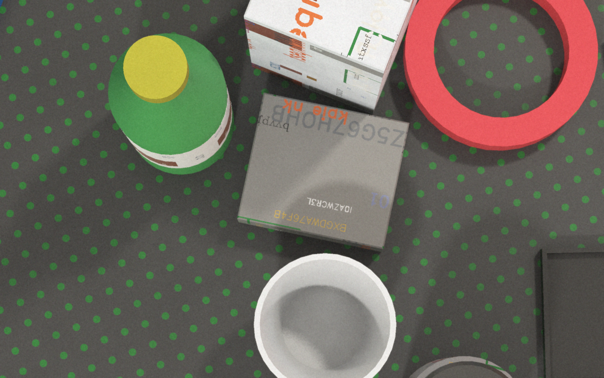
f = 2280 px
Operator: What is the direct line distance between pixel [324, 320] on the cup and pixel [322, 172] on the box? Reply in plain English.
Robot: I get 85 millimeters.
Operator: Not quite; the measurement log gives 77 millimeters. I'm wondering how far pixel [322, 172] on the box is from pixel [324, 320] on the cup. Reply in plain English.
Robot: You said it's 77 millimeters.
